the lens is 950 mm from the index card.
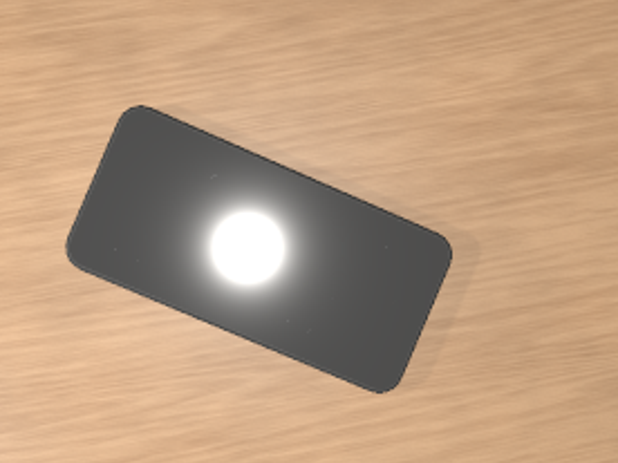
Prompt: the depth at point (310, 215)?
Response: Estimated at 299 mm.

